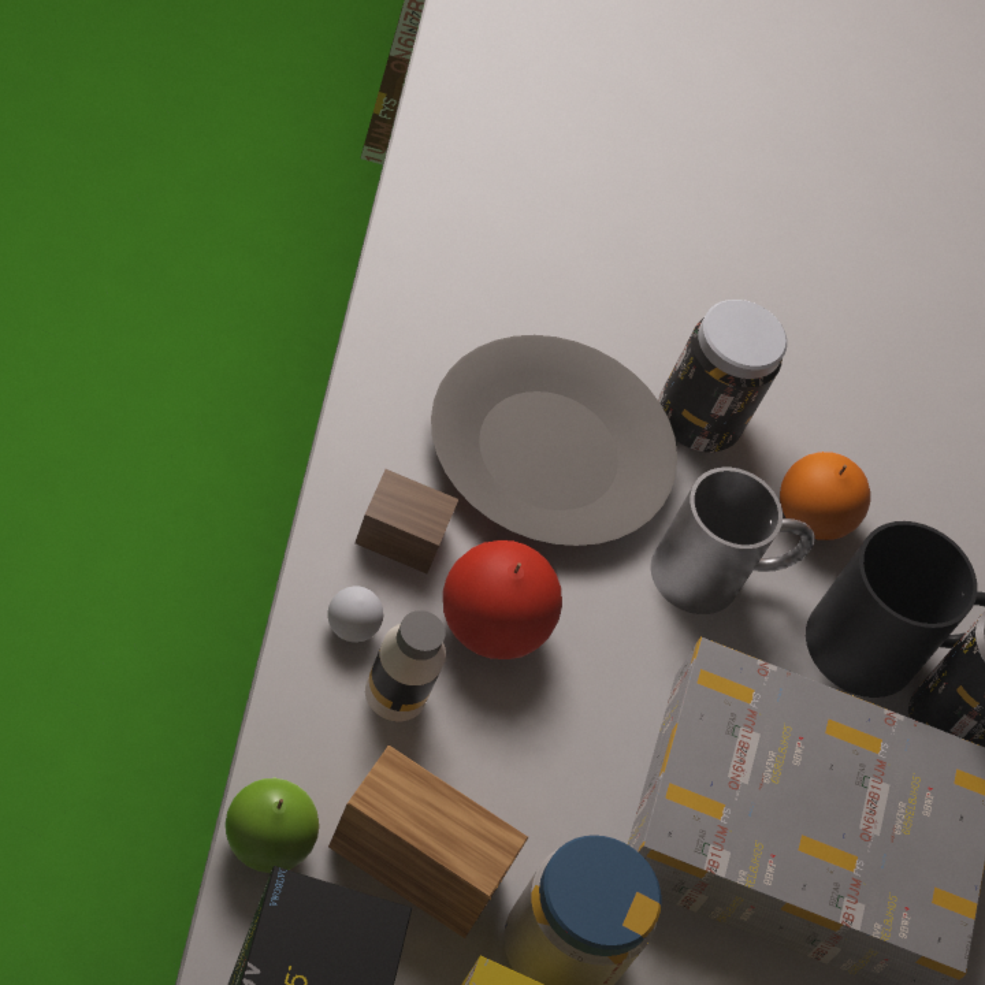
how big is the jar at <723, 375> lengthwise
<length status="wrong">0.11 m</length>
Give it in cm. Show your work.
Depth ≈ 158.4 cm
Opposite edges: (685, 445), (760, 306)
Apparent size = √((760 − 685)² + (445 − 306)²) = 158 px
Focal length ≈ 2140 px
Actual size = depth × apparent size ÷ focal length = 158.4 × 158 ÷ 2140 = 11.7 cm
